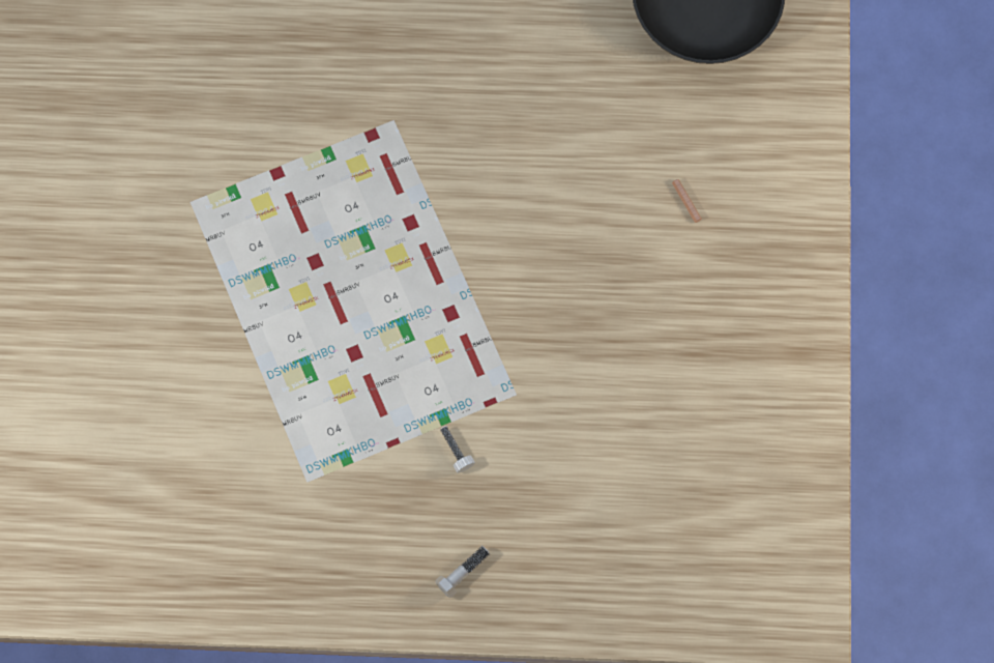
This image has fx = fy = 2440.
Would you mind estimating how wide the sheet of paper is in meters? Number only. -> 0.21
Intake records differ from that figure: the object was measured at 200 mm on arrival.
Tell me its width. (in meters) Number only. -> 0.2
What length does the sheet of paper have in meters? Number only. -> 0.28
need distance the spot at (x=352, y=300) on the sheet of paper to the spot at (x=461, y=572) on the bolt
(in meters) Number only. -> 0.27
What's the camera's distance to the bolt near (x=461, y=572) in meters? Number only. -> 2.11
